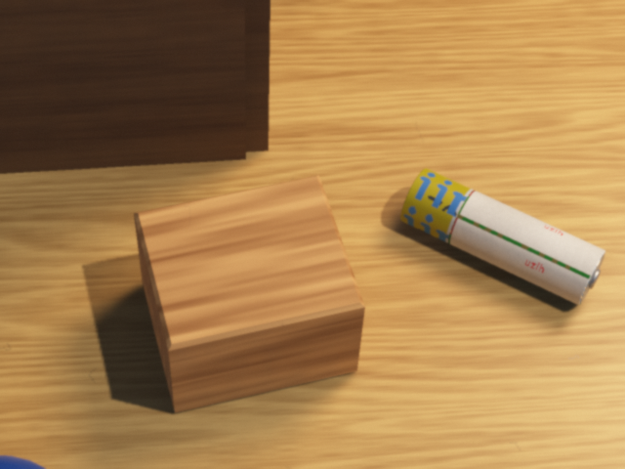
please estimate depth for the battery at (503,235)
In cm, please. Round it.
49

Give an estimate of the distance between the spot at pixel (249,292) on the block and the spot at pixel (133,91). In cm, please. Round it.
9

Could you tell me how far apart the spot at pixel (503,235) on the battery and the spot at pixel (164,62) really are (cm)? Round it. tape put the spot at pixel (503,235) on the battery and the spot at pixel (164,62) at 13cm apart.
13

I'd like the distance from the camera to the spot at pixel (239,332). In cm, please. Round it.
43

